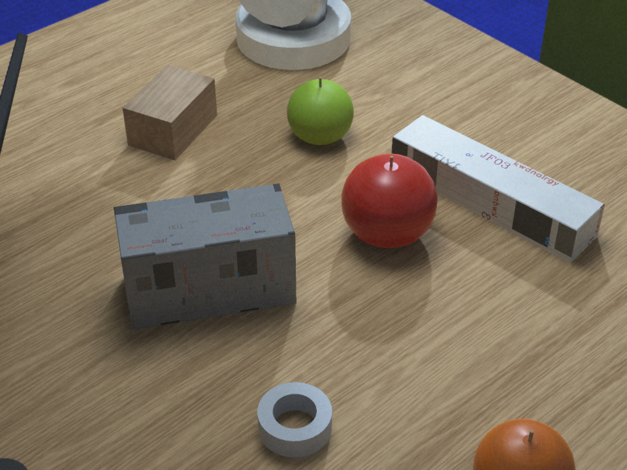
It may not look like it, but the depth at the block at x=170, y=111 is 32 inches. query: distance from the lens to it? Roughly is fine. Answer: Along the camera's viewing axis, the block at x=170, y=111 is 32 inches out.
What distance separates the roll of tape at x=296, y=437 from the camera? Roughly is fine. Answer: The camera depth at the roll of tape at x=296, y=437 is 24 inches.
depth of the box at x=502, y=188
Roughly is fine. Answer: Relative to the camera, the box at x=502, y=188 sits at a depth of 30 inches.
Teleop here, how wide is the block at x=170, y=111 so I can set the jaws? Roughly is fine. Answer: The block at x=170, y=111 has a width of 2 inches.
